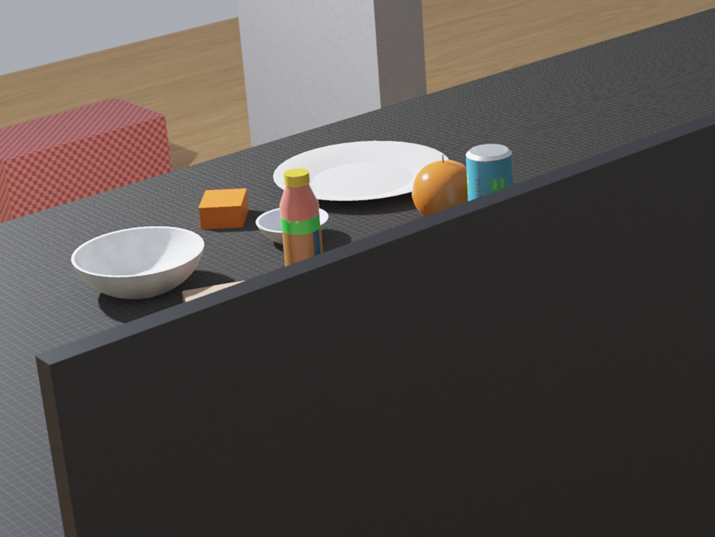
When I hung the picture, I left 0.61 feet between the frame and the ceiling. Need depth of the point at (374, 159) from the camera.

~7.4 feet

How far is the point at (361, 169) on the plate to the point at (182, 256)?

~1.3 feet

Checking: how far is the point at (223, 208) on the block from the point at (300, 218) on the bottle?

~0.8 feet

